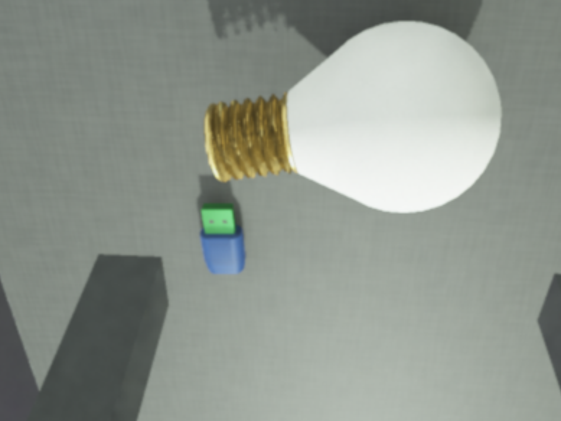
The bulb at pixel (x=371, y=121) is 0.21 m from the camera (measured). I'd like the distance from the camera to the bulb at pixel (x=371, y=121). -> 0.21 m
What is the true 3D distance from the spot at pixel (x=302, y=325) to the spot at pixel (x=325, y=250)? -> approx. 0.058 m
